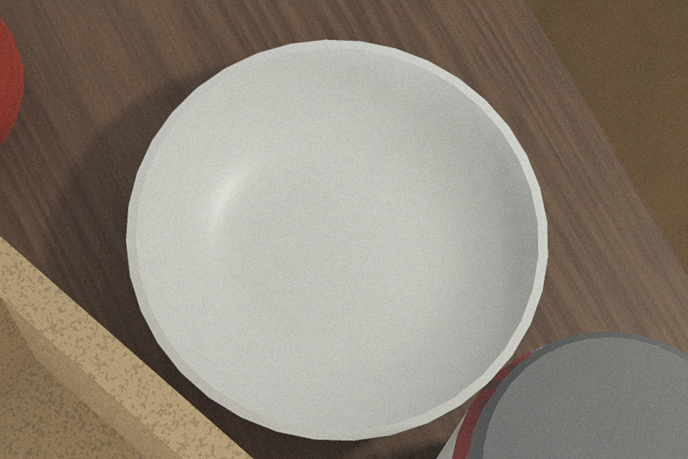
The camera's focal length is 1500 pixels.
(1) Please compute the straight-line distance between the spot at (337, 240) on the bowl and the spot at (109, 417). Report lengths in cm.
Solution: 9.7
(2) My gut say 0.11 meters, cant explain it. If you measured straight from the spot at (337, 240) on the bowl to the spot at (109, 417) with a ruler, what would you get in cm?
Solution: 9.7
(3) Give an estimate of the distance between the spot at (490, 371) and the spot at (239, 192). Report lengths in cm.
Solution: 10.5
